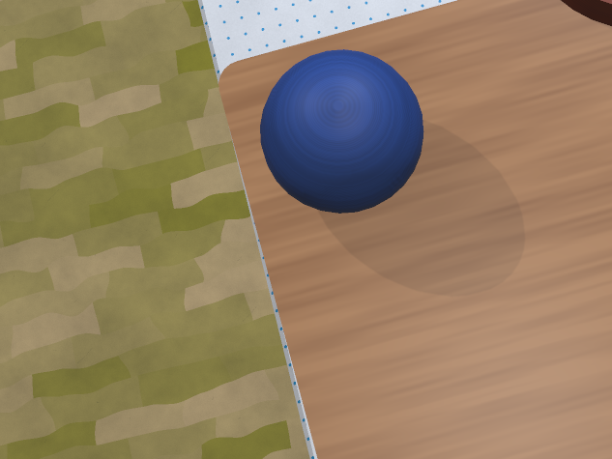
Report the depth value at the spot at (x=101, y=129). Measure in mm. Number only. 1588
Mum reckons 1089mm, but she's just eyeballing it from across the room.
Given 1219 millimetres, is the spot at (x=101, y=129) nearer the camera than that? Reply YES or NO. NO
